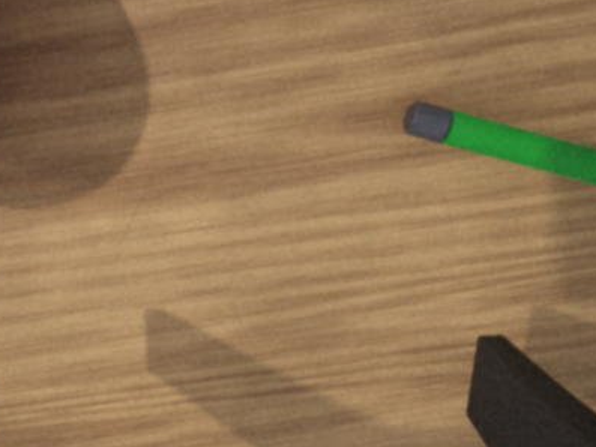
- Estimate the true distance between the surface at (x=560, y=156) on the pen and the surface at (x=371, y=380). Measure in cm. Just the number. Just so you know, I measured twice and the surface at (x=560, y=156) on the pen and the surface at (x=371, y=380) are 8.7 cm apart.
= 8.7
